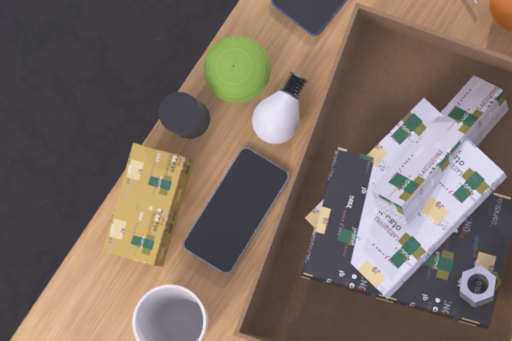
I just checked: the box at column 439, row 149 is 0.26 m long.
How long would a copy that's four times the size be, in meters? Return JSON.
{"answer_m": 1.04}

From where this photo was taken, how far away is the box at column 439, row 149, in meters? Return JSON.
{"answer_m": 3.37}

